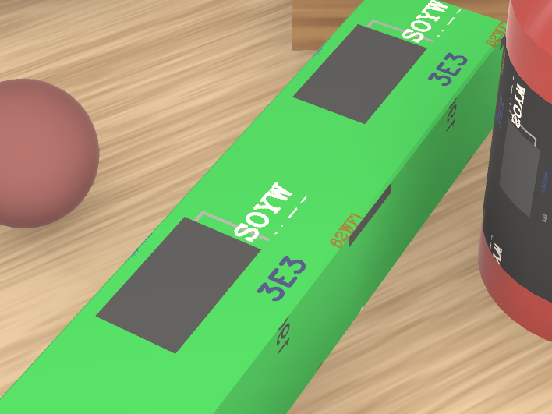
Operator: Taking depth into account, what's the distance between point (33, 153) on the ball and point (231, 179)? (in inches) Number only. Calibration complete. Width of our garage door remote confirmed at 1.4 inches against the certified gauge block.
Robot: 2.2
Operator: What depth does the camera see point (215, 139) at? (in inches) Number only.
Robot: 16.9
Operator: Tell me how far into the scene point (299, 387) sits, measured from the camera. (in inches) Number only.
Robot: 13.9
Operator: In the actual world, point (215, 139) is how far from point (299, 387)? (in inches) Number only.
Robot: 4.1
